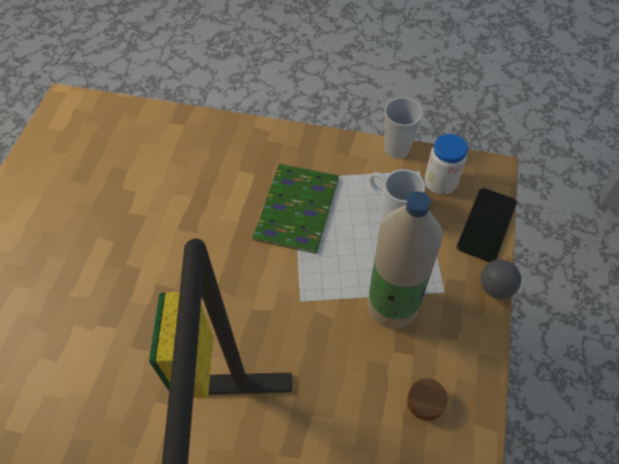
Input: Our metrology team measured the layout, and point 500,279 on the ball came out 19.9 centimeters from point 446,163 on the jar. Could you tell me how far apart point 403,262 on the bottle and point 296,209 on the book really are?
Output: Approx. 30.8 centimeters
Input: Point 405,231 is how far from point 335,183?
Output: Approx. 33.5 centimeters
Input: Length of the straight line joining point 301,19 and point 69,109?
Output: Approx. 152.6 centimeters
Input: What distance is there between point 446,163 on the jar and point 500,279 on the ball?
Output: 19.9 centimeters
